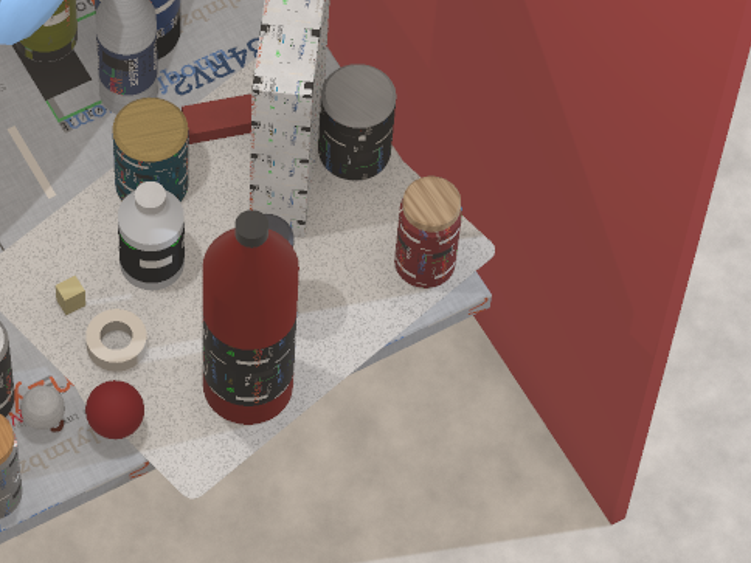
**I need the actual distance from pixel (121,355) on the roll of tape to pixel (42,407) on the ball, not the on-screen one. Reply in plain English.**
The vector from pixel (121,355) on the roll of tape to pixel (42,407) on the ball has a length of 0.1 metres.

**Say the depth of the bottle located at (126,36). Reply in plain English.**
The depth of the bottle located at (126,36) is 3.19 metres.

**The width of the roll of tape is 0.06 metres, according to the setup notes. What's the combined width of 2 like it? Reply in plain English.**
That would be 0.12 metres.

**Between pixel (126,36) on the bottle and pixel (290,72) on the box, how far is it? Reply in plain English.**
In the real scene, pixel (290,72) on the box and pixel (126,36) on the bottle are separated by 0.24 metres, point to point.

